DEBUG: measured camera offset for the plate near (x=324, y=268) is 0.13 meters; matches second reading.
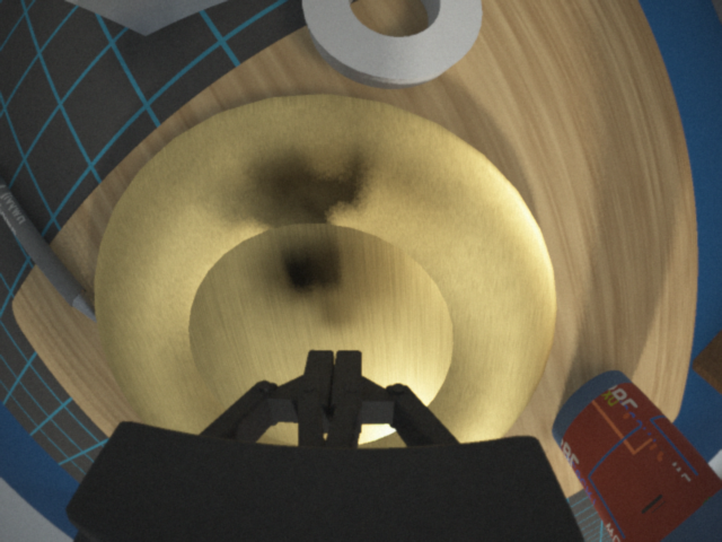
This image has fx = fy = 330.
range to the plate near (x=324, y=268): 0.13 meters
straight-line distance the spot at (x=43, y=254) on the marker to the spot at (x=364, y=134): 0.17 meters
